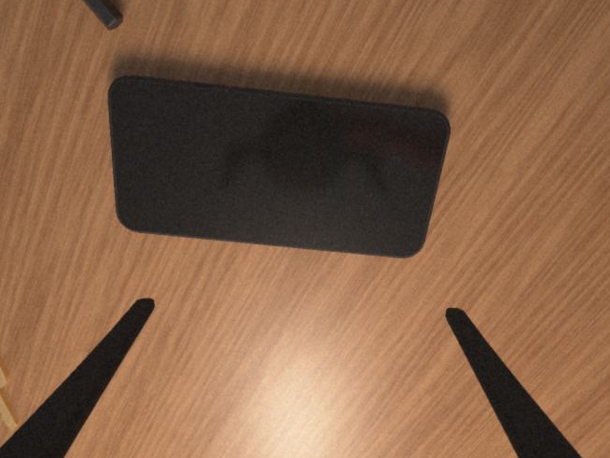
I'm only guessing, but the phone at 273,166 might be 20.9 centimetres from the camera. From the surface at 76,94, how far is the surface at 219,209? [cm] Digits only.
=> 8.2
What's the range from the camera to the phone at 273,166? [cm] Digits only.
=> 18.9
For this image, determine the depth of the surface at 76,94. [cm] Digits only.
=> 18.5
